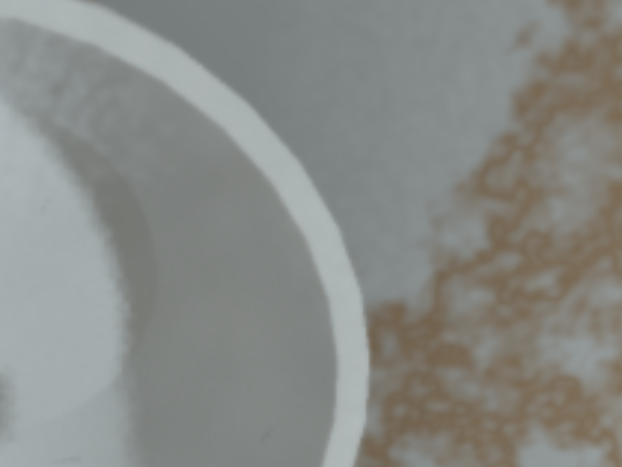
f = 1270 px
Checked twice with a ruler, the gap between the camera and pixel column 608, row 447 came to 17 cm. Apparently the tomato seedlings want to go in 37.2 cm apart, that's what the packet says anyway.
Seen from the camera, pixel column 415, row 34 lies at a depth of 14.3 cm.
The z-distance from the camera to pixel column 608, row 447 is 17 cm.
